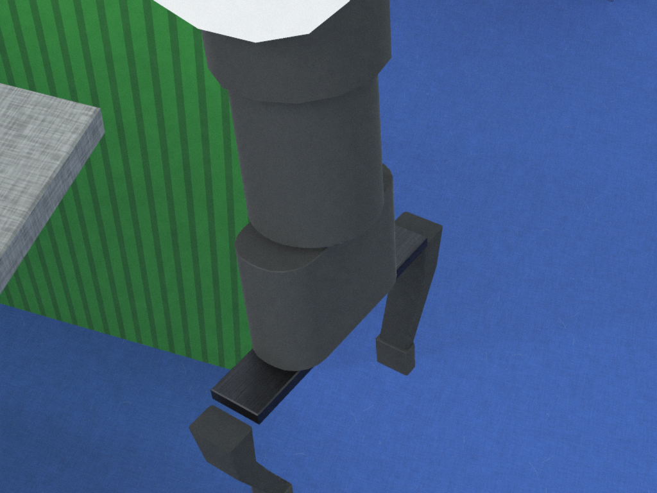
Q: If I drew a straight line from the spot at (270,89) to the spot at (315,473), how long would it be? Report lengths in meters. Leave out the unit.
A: 1.307
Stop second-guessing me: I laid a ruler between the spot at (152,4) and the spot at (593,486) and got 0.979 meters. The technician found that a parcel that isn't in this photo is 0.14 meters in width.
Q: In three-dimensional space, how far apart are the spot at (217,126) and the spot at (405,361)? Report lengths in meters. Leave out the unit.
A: 0.808
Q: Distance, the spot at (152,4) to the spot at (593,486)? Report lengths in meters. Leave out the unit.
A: 0.979
